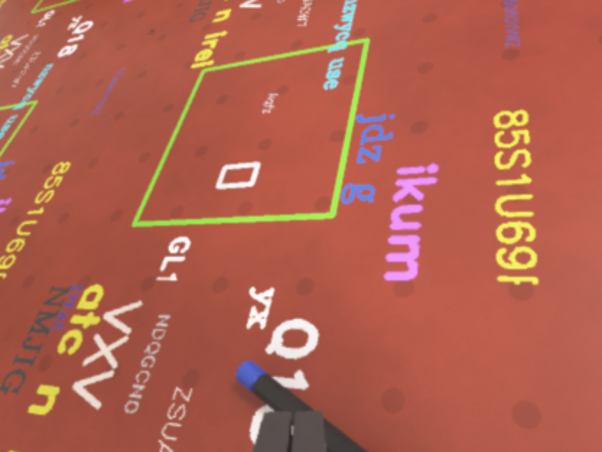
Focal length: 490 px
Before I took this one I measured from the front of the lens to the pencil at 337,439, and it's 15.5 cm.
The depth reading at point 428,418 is 15.5 cm.
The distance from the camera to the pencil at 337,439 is 15.5 cm.
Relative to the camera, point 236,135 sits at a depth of 27 cm.
